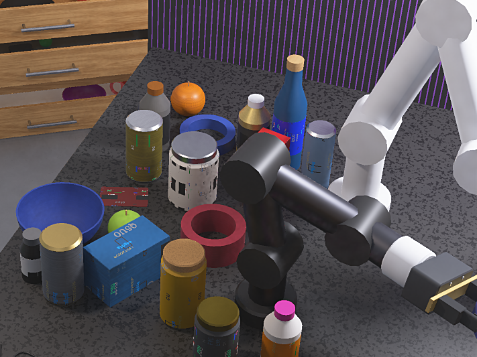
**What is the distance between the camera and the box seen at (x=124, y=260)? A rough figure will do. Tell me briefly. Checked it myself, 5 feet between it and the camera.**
Along the camera's viewing axis, the box seen at (x=124, y=260) is 5 feet out.

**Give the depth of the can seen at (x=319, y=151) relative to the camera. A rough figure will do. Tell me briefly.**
The can seen at (x=319, y=151) sits 6 feet from the camera.

